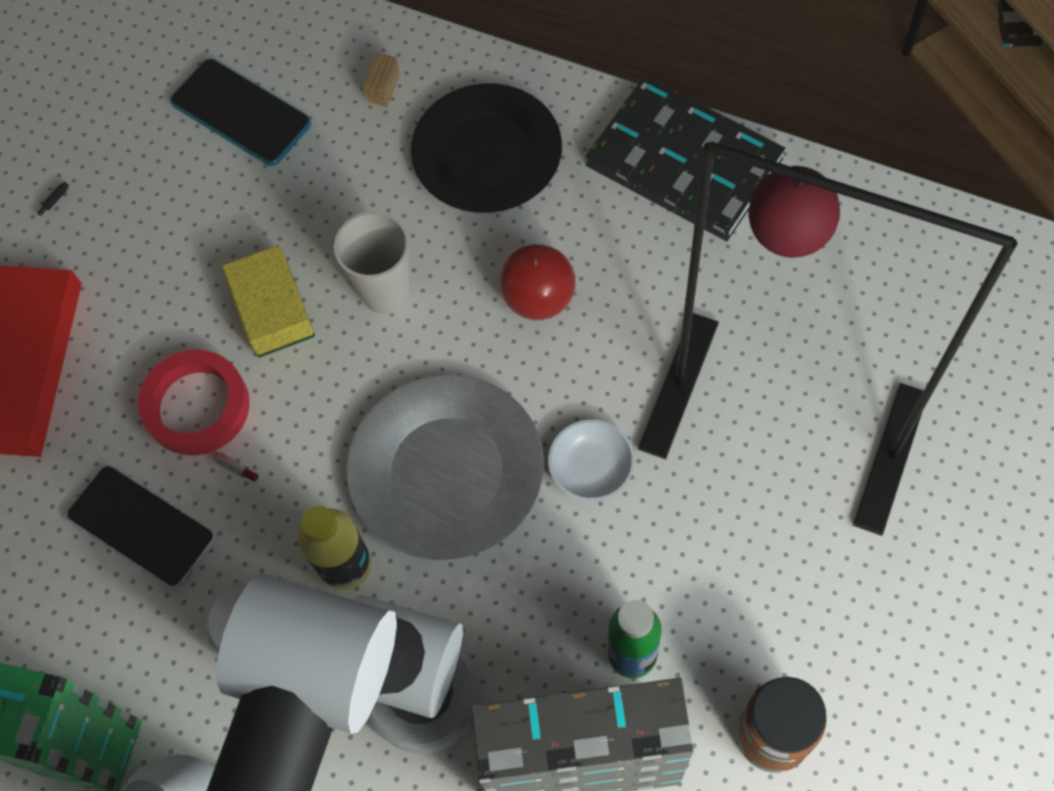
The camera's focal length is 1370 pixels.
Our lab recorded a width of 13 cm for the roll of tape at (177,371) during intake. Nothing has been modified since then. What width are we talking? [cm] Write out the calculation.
Actual span ~ 13.0 cm (from the question)
Answer: 13.0 cm
